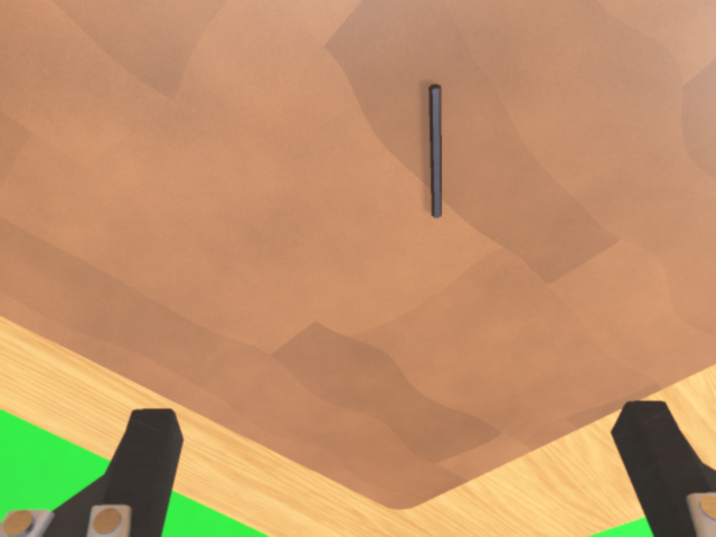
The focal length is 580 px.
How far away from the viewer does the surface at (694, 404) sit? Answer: 28.3 cm.
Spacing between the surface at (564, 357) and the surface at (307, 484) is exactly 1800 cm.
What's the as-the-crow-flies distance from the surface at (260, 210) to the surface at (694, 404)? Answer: 23.3 cm.
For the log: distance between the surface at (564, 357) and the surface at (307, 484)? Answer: That 1800 cm doesn't fit this picture. I'd estimate 15.7 cm.
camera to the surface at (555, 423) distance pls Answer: 28.5 cm.
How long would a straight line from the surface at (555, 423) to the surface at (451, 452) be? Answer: 5.4 cm.
